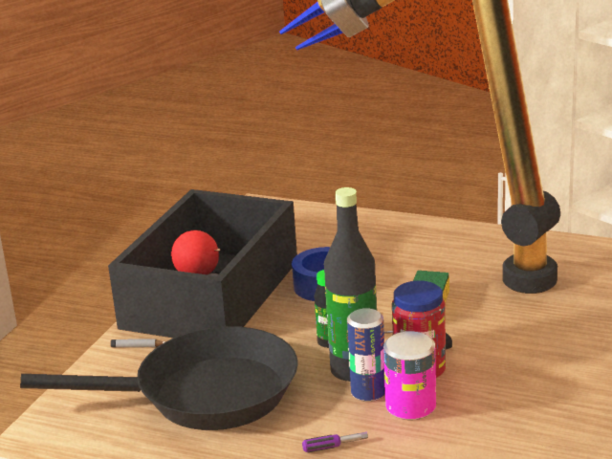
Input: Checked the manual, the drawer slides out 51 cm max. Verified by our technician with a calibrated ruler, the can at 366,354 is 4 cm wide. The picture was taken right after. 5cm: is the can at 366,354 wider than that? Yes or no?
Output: No.
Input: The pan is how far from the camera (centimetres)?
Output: 160
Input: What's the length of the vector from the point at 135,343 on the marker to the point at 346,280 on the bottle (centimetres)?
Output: 33
